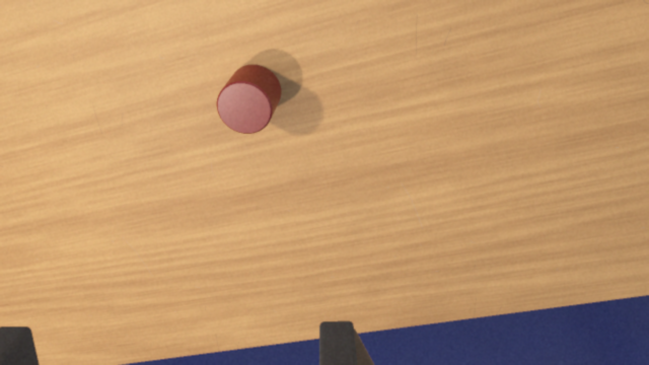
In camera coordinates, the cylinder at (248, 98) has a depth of 0.412 meters.
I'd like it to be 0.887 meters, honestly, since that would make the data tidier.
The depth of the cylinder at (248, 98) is 0.412 meters.
